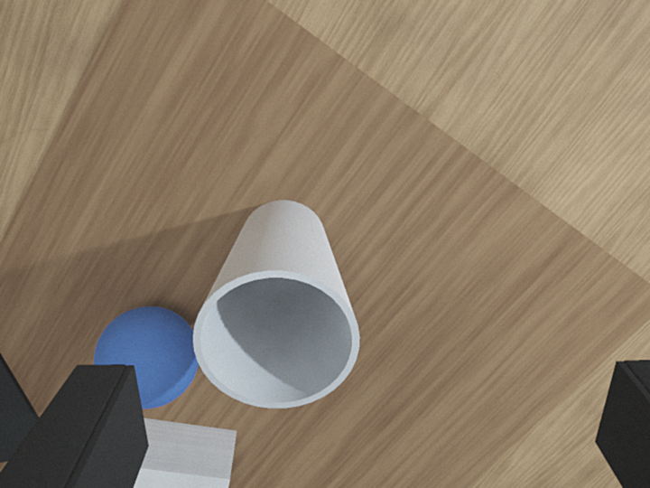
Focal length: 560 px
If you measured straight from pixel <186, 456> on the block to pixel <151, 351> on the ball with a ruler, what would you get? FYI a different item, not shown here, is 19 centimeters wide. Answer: 10 centimeters
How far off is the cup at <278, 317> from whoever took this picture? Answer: 29 centimeters
